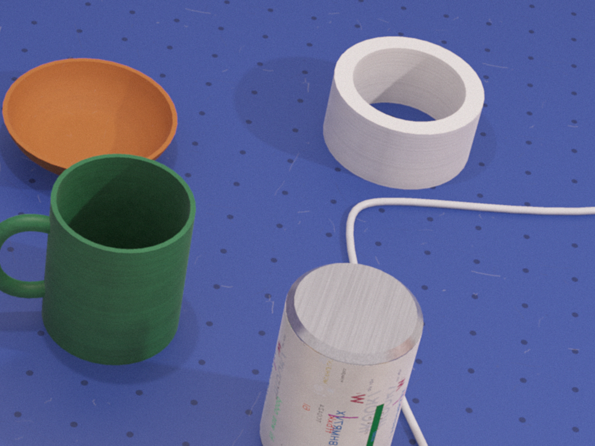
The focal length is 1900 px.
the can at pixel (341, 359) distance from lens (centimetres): 98.1
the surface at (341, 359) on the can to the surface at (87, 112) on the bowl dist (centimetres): 34.3
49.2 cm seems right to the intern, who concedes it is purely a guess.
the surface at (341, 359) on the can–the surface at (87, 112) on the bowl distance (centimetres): 34.3
